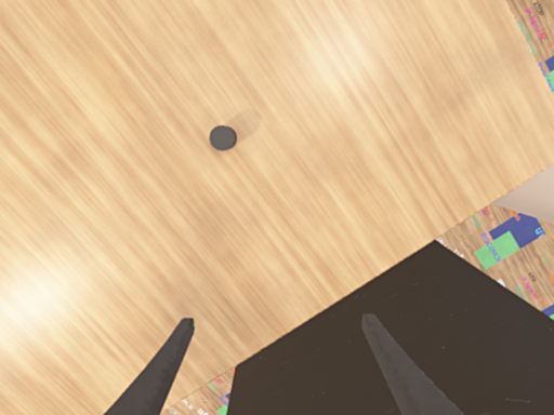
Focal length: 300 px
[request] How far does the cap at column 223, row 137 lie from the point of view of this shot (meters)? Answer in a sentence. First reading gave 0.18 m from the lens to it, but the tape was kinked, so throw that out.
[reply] I'd estimate 0.205 m.
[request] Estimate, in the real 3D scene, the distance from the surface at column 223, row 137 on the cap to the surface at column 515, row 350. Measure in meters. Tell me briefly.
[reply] Somewhere around 0.567 m.
